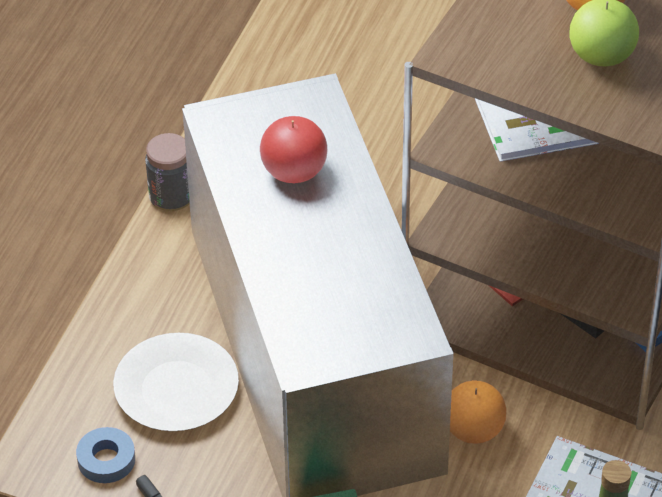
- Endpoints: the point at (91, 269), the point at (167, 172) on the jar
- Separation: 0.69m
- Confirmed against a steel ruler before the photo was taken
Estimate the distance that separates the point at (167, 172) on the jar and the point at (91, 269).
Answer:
It's 0.69m, as stated.
